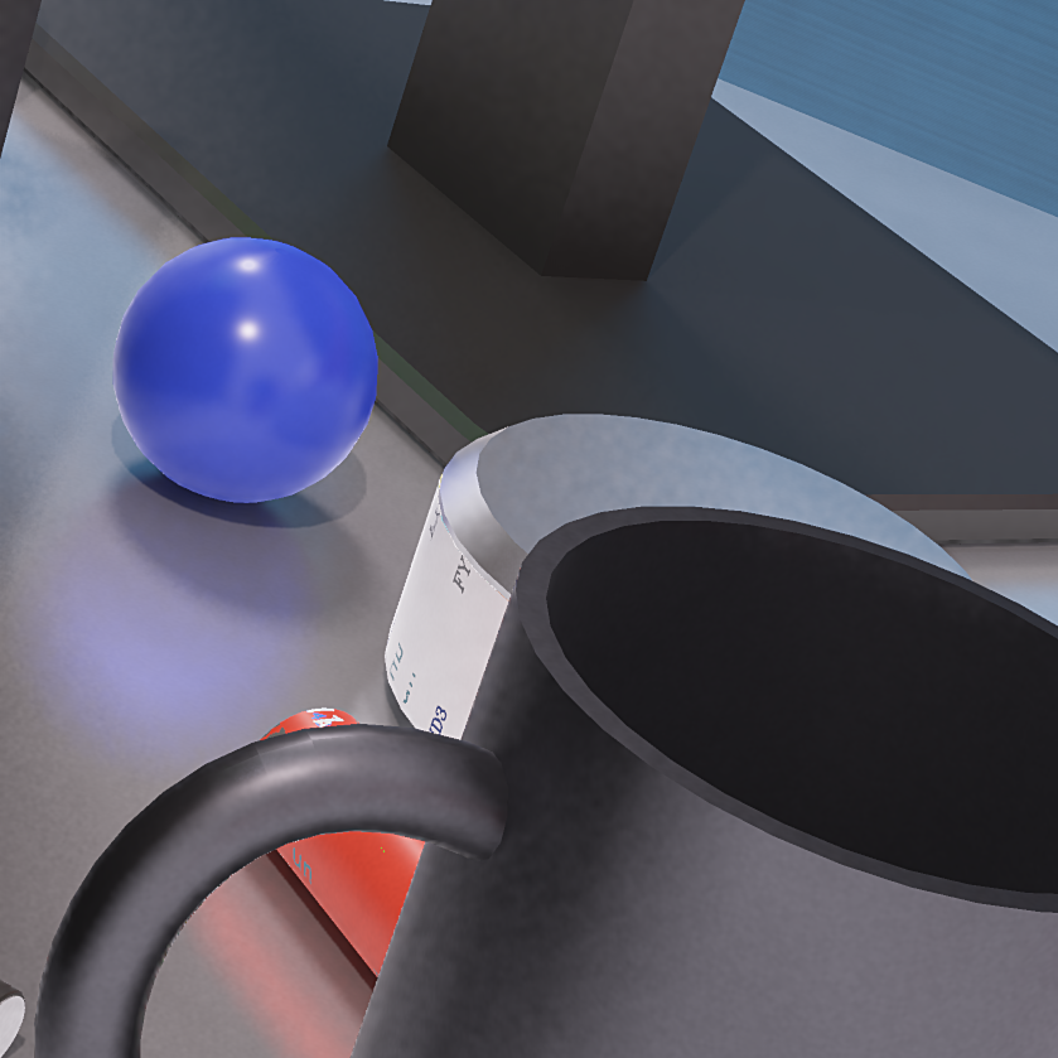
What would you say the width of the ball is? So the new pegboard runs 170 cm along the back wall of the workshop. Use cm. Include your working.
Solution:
Depth ≈ 51.8 cm
Edge pixels: (152, 276), (339, 463)
Apparent size = √((339 - 152)² + (463 - 276)²) = 264 px
Focal length ≈ 3480 px
Real size = depth · apparent size / focal length = 51.8 · 264 / 3480 = 3.9 cm
